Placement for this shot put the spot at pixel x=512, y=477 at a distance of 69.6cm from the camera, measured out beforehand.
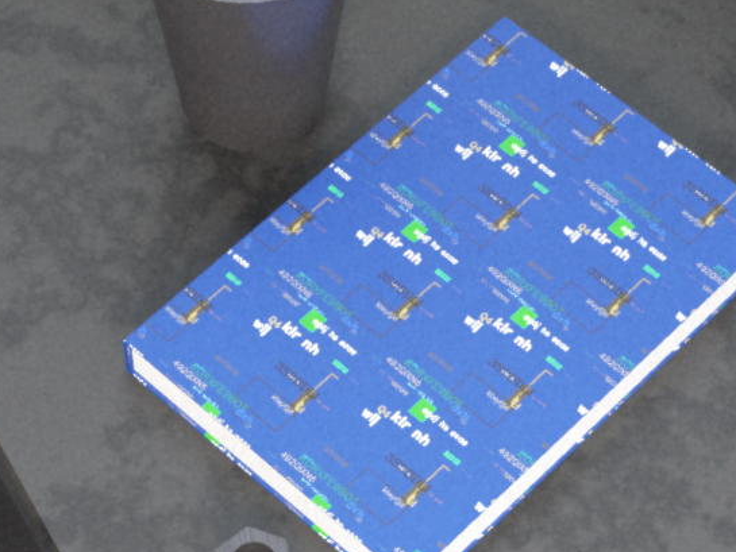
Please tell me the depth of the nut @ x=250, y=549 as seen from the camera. roughly 69.5cm
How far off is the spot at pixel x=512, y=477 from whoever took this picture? 69.6cm
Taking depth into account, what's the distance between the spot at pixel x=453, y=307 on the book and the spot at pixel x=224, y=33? roughly 9.8cm
